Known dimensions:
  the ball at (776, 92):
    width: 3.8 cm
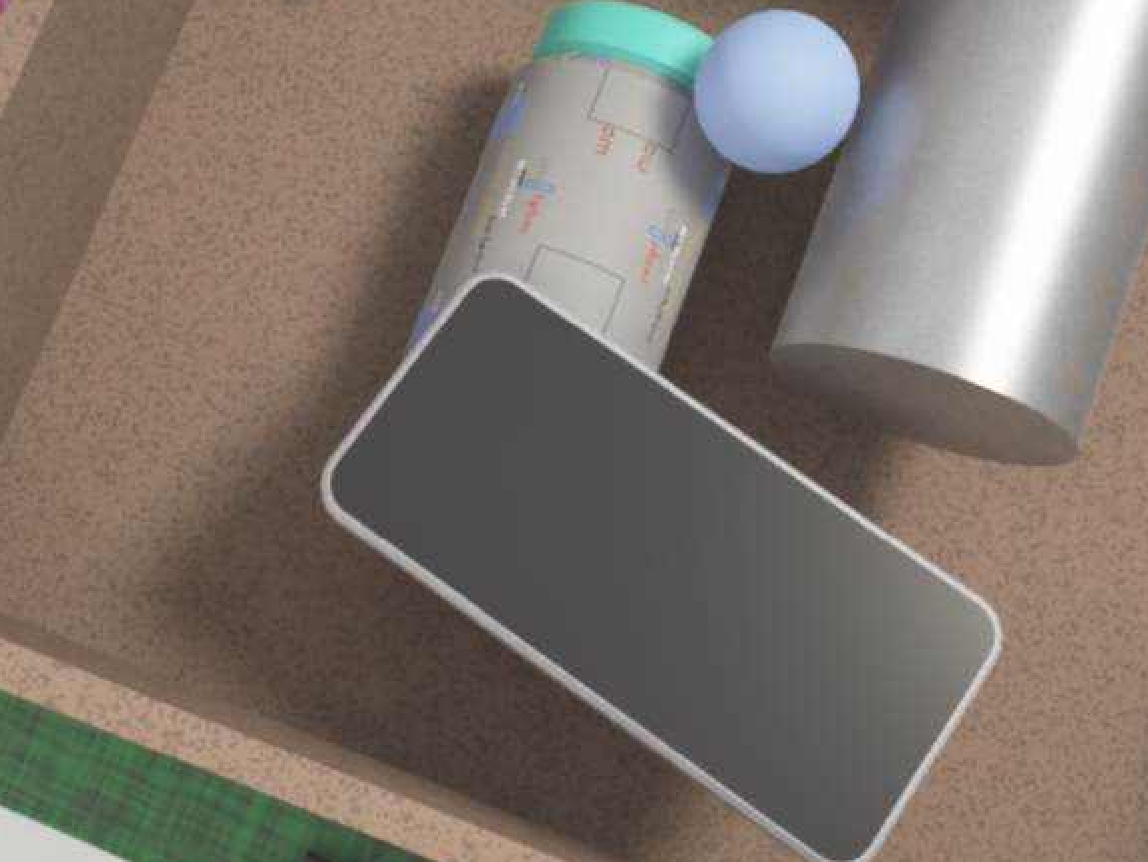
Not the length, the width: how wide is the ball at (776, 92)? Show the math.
True span ≈ 3.8 cm, as given
Answer: 3.8 cm
